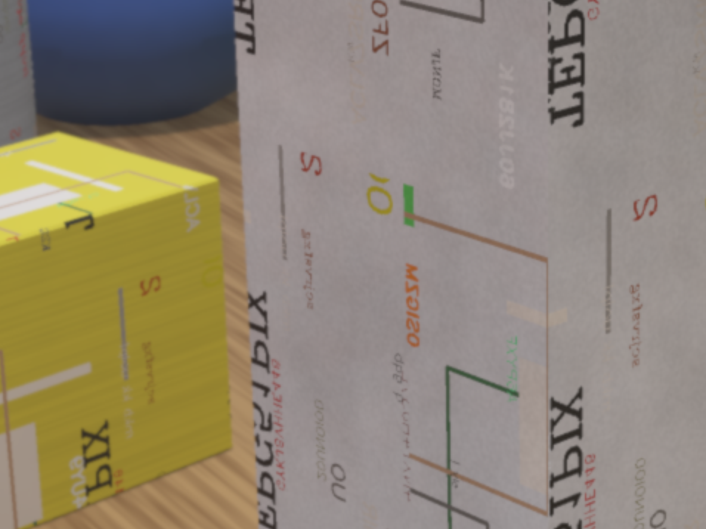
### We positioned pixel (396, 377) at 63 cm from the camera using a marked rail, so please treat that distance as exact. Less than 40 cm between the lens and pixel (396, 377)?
no

